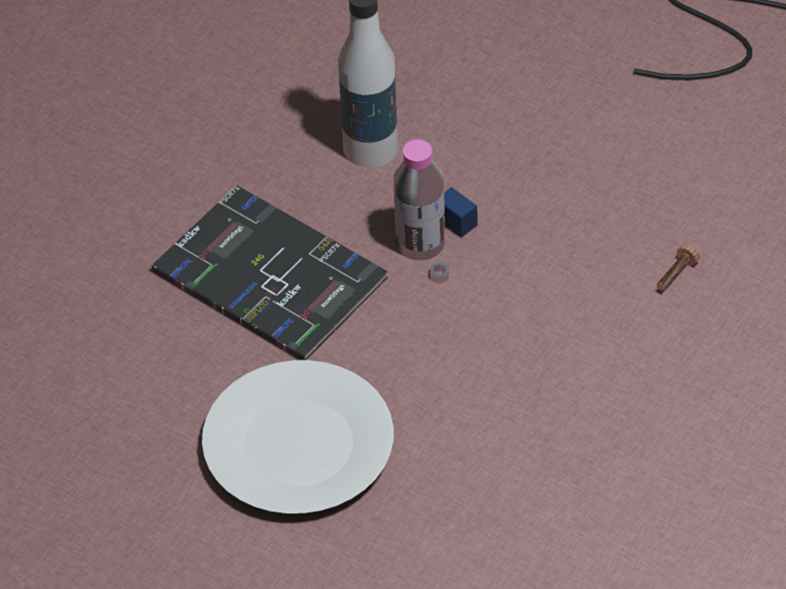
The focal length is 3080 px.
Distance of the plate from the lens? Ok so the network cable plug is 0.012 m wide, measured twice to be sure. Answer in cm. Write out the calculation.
True span ≈ 19.0 cm
Edges: (203, 436), (392, 436)
Span in the image = 392 − 203 = 189 px
Distance = focal length × true span ÷ span in the image = 3080 × 19.0 ÷ 189 = 309.6 cm
